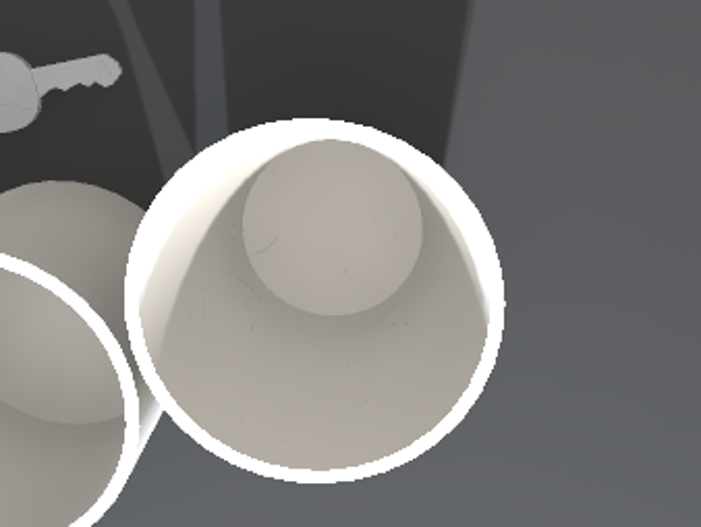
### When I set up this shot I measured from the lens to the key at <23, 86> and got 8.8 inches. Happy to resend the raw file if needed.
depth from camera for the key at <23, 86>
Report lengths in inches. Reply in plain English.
The key at <23, 86> sits 8.8 inches from the camera.

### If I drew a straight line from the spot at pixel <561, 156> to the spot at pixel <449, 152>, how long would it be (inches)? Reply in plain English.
A straight line from the spot at pixel <561, 156> to the spot at pixel <449, 152> would be 0.9 inches long.

